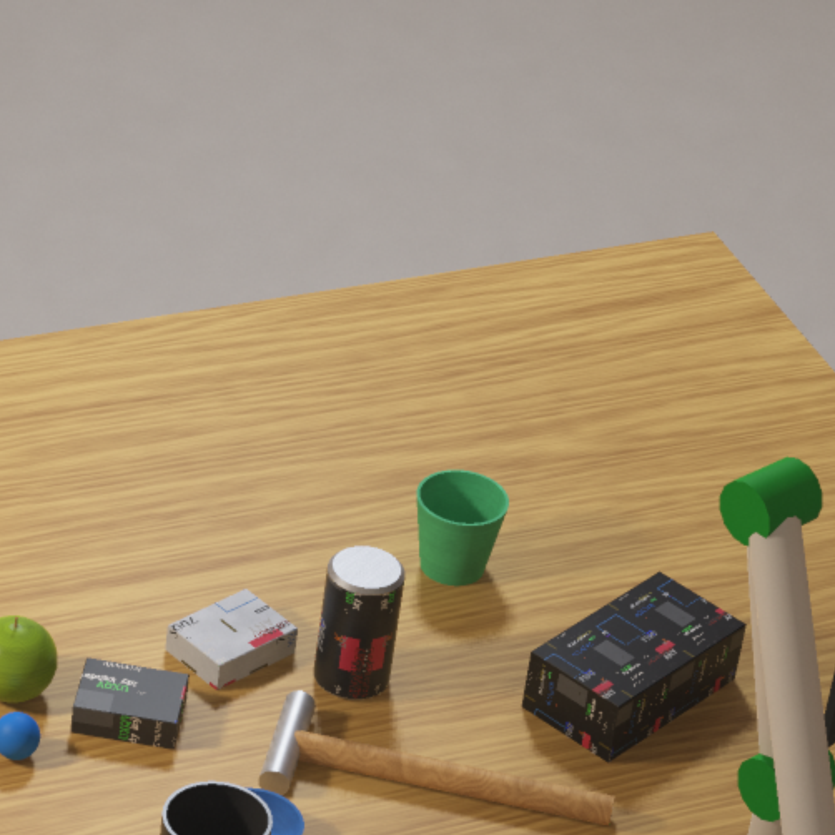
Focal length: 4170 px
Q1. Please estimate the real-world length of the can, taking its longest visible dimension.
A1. Estimated 0.4ft.

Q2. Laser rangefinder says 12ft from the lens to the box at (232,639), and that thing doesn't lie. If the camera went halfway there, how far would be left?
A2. It works out to 6ft.

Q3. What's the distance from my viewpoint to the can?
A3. 11.8ft from the camera.

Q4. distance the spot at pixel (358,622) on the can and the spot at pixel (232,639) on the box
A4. Straight line: 0.4ft.

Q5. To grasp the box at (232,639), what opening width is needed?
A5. 0.3ft wide.

